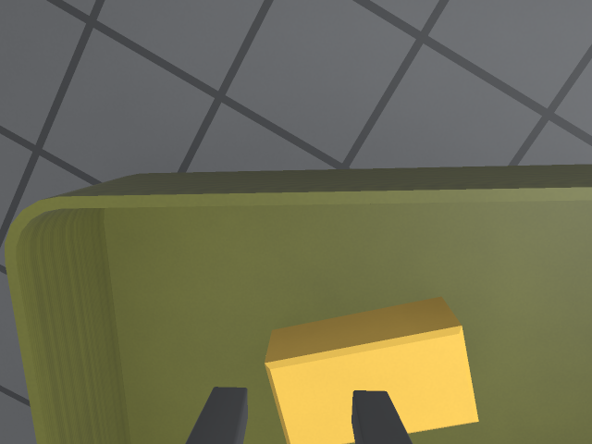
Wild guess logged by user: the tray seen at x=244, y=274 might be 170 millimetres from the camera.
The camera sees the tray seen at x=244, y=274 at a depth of 141 millimetres.
